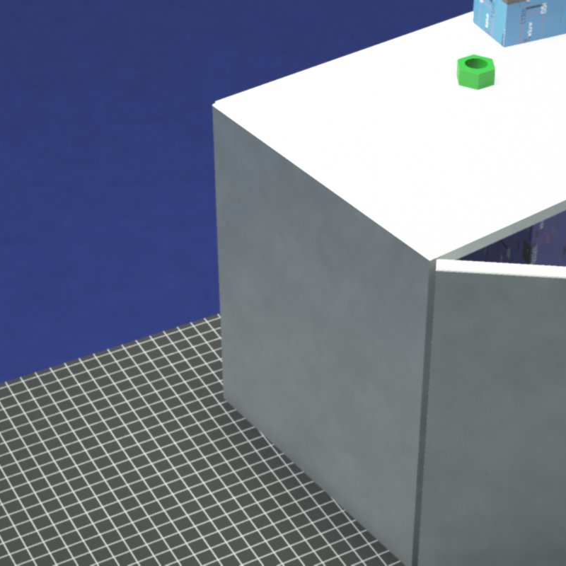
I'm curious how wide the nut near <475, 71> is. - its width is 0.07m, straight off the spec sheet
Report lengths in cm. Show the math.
Actual span: about 7.0 cm (your figure)
There's nothing to calculate: the width is 7.0 cm.
